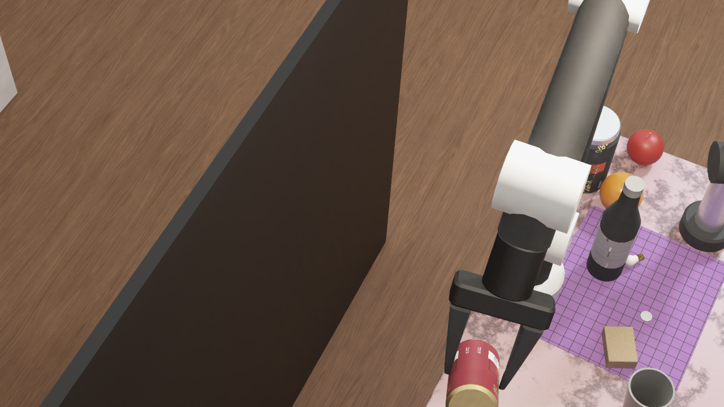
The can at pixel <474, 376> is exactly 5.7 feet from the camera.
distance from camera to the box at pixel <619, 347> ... 7.1 feet
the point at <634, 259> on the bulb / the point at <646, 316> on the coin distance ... 0.4 feet
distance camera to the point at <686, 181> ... 8 feet
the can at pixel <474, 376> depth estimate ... 5.7 feet
